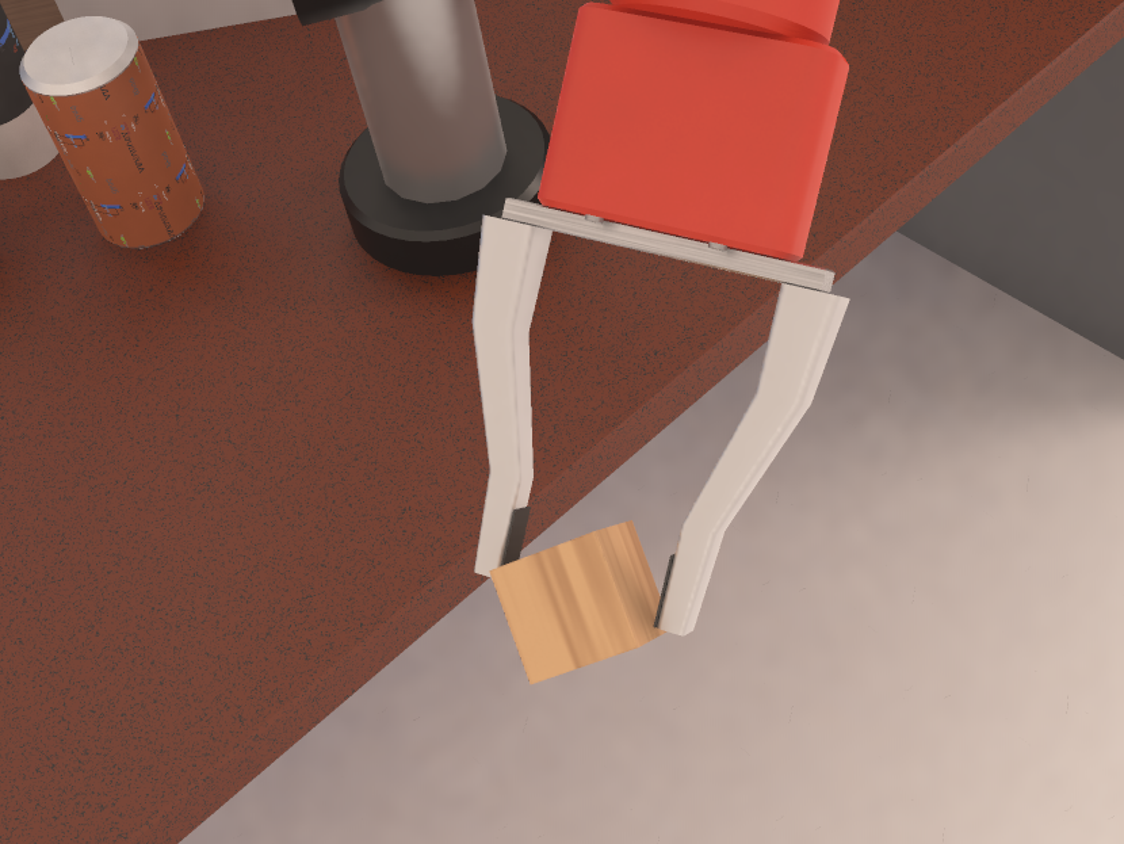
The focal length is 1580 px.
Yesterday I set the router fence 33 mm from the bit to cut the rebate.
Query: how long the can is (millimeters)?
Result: About 132 mm.
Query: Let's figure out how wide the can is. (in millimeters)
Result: Probably around 64 mm.
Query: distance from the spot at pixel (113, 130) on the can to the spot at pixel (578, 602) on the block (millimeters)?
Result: approx 564 mm
